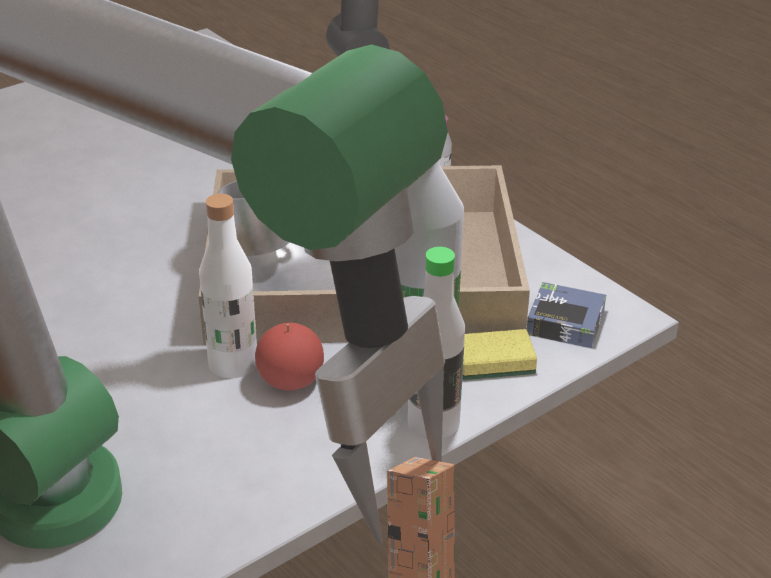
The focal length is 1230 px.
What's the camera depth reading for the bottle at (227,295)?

Along the camera's viewing axis, the bottle at (227,295) is 1.39 meters out.

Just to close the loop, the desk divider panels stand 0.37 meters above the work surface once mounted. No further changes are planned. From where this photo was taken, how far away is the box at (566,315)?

The range from the camera to the box at (566,315) is 1.53 meters.

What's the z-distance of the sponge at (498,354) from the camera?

The sponge at (498,354) sits 1.47 meters from the camera.

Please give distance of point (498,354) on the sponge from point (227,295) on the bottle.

From point (498,354) on the sponge to point (227,295) on the bottle it is 0.33 meters.

